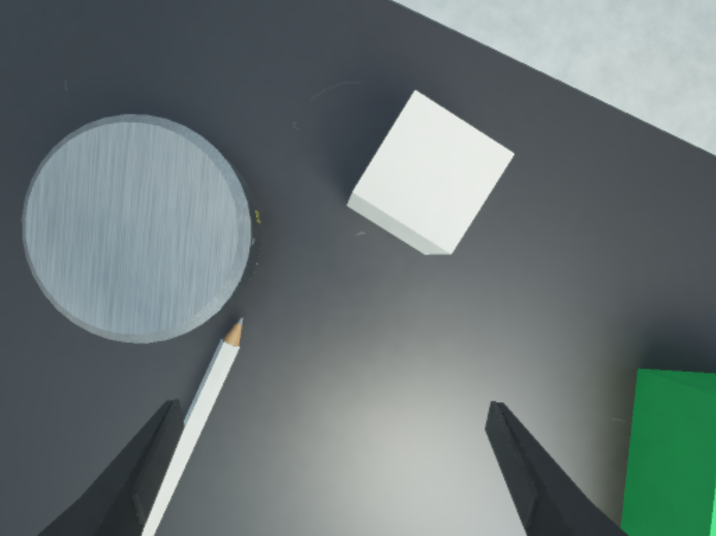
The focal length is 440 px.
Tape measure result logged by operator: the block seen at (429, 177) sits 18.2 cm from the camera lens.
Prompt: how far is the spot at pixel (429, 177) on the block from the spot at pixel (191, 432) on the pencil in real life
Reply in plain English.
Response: 16.7 cm

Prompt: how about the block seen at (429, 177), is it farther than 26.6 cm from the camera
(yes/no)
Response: no

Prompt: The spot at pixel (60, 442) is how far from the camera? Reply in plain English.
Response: That's 21.9 cm.

